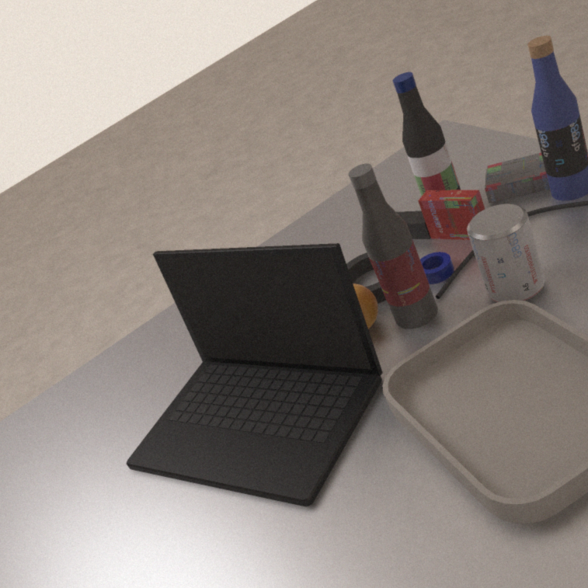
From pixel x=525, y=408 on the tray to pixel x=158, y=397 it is 55 centimeters.
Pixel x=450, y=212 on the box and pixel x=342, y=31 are 391 centimeters apart.
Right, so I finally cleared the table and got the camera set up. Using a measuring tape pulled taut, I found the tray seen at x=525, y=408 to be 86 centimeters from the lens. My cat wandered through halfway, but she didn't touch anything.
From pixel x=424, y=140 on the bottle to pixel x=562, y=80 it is 20 centimeters.
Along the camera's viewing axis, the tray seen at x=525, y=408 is 86 centimeters out.
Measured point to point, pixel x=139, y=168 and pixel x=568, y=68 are 224 centimeters apart.
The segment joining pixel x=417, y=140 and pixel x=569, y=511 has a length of 61 centimeters.
